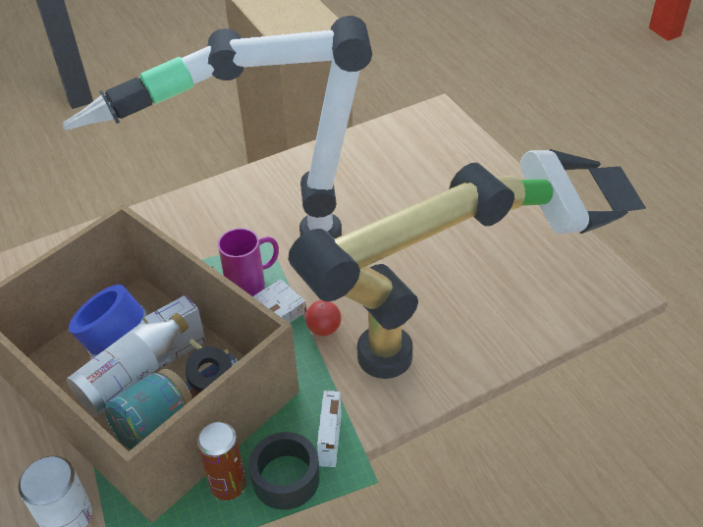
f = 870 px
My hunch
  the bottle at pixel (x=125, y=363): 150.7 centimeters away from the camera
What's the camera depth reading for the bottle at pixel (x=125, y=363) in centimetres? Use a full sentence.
The z-distance from the camera to the bottle at pixel (x=125, y=363) is 123.3 centimeters.
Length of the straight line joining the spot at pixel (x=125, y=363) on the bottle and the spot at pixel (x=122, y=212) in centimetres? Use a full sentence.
The direct distance between the spot at pixel (x=125, y=363) on the bottle and the spot at pixel (x=122, y=212) works out to 32.3 centimeters.
